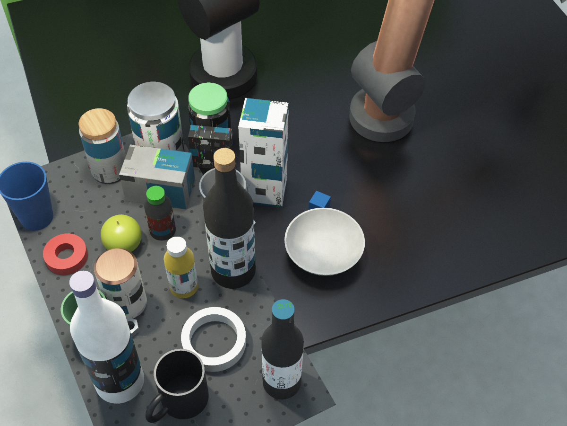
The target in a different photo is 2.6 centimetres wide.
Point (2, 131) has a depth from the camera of 241 centimetres.
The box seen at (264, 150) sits 132 centimetres from the camera.
